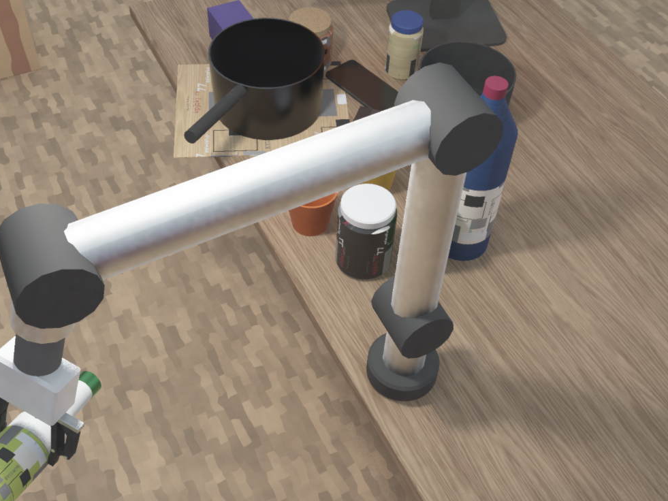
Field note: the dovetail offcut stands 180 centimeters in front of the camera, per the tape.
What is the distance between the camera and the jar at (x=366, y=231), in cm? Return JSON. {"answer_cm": 119}
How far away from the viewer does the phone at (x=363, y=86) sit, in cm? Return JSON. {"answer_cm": 156}
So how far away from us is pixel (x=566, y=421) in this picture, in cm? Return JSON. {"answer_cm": 113}
